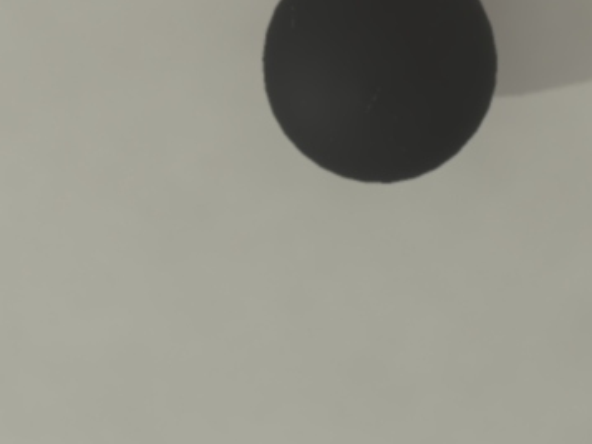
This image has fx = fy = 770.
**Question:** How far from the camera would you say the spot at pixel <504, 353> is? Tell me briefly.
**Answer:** 288mm or so.

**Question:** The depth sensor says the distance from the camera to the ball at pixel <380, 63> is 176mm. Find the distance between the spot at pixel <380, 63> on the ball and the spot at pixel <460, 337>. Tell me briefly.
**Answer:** 132mm

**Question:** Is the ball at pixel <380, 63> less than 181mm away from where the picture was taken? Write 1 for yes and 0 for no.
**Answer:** 1

